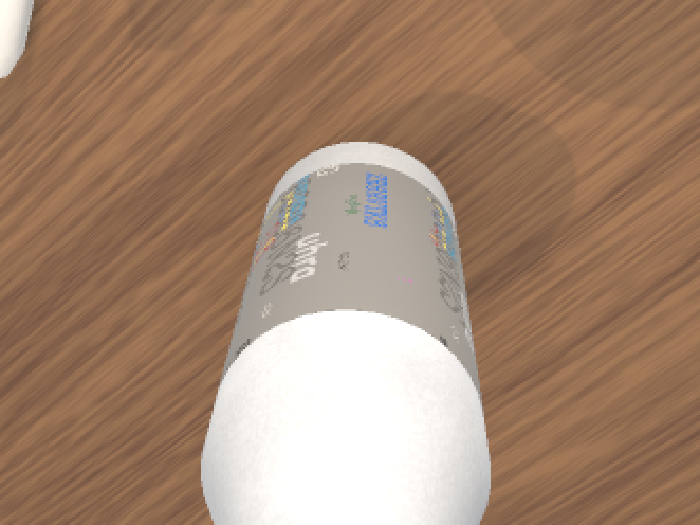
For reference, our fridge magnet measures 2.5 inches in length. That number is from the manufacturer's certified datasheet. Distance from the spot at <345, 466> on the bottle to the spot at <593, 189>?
5.2 inches
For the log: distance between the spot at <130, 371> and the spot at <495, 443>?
3.9 inches
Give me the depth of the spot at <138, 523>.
12.2 inches
